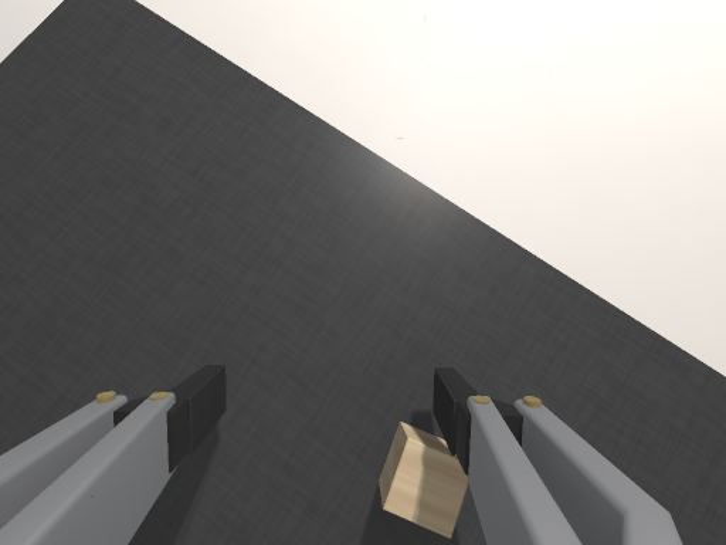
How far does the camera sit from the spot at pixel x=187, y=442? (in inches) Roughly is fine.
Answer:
4
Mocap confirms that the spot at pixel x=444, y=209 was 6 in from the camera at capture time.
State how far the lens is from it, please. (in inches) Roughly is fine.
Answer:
6
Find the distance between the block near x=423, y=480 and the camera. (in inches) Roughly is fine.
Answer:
4
